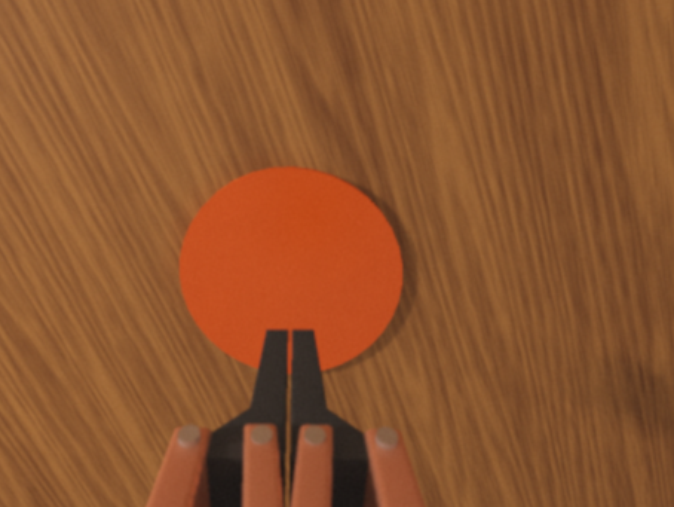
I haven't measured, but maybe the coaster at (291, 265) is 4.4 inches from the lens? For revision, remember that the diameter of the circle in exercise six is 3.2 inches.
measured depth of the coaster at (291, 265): 7.6 inches.
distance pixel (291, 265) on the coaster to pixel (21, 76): 5.2 inches.
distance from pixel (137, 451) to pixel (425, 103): 8.9 inches.
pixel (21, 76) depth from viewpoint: 6.5 inches.
